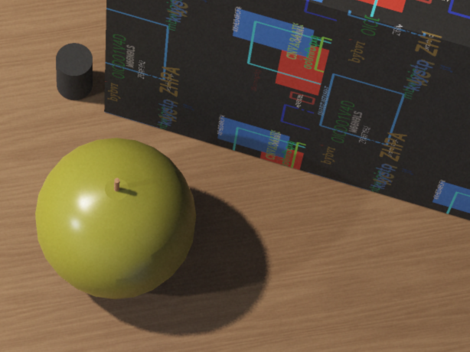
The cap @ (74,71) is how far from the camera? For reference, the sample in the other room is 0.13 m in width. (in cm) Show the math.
Real size ≈ 1.8 cm
Edges: (56, 71), (92, 71)
Size in the image = 92 - 56 = 36 px
Focal length ≈ 1900 px
Distance = focal length × real size / size in the image = 1900 × 1.8 / 36 = 95.0 cm
